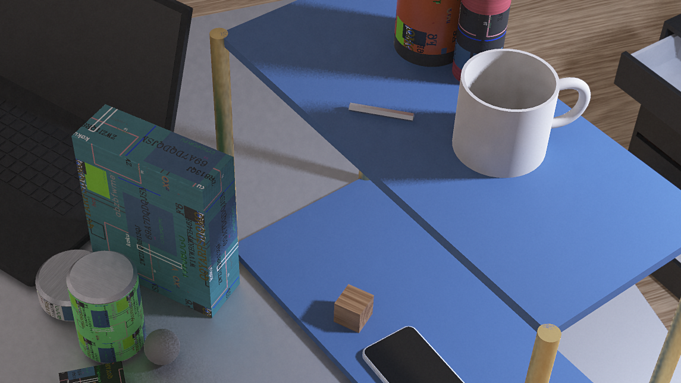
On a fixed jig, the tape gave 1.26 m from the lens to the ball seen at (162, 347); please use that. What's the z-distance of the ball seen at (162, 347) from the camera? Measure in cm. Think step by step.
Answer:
Distance ≈ 126.0 cm (your figure)
So the depth is 126.0 cm.
